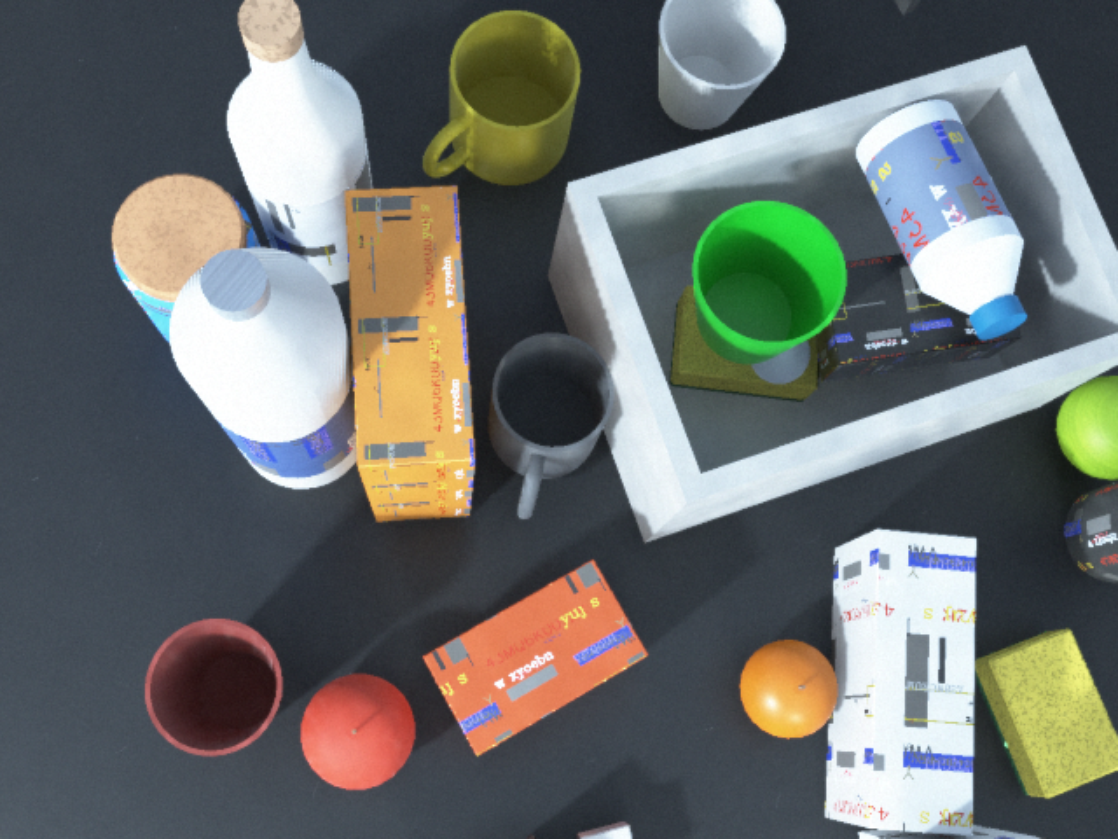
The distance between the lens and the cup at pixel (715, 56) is 39.6in.
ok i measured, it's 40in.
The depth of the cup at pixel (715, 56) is 40in.
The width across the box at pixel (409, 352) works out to 2.4in.
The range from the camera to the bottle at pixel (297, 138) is 29.7in.
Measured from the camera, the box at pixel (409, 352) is 29.4in away.
